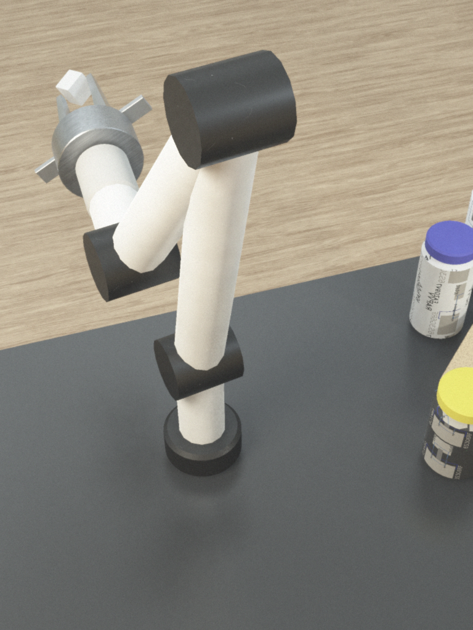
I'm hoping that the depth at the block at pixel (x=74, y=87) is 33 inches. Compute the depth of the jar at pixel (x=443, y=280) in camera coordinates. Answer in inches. About 38.9 inches.
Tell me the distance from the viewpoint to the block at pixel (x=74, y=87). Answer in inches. About 37.5 inches.
